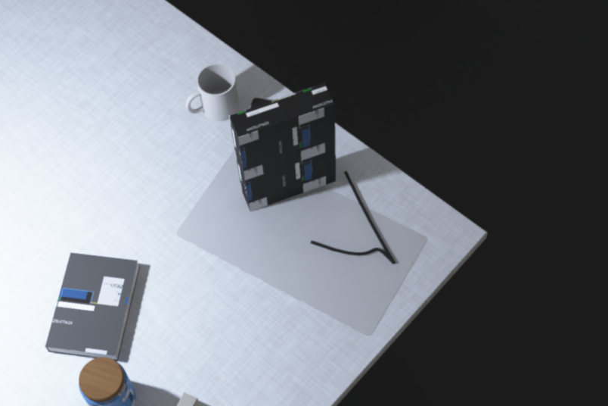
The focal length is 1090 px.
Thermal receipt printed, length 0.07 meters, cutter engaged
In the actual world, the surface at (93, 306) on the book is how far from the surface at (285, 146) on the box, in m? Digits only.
0.49

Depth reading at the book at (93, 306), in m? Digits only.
2.12

